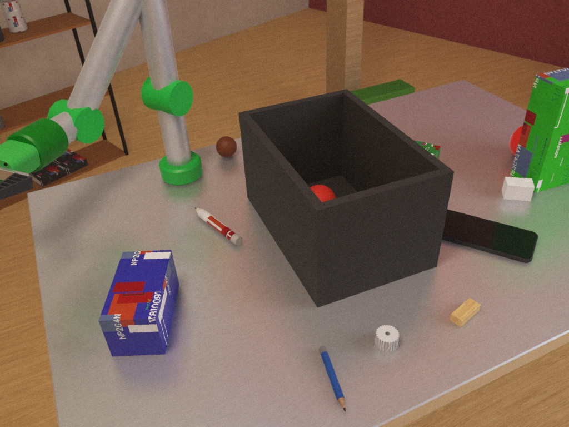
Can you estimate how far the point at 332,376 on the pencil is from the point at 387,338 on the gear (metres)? Approx. 0.088 metres.
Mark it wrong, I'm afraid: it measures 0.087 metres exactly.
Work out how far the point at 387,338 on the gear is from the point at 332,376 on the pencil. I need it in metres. 0.087 metres.
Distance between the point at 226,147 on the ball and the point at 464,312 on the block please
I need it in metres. Approx. 0.562 metres.
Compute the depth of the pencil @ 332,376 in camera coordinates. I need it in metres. Approx. 0.624 metres.
